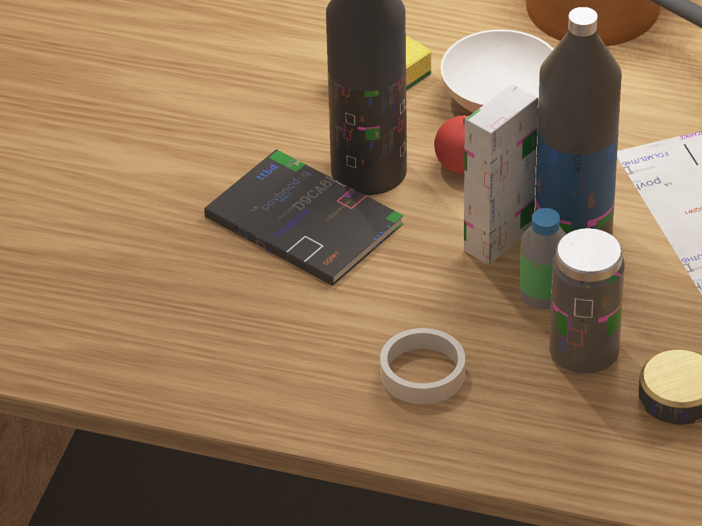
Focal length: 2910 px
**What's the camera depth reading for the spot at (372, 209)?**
10.8 feet, roughly.

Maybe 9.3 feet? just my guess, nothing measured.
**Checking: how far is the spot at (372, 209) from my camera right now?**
I'd say 10.8 feet.

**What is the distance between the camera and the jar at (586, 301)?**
Depth: 10 feet.

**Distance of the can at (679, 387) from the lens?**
The depth is 10 feet.

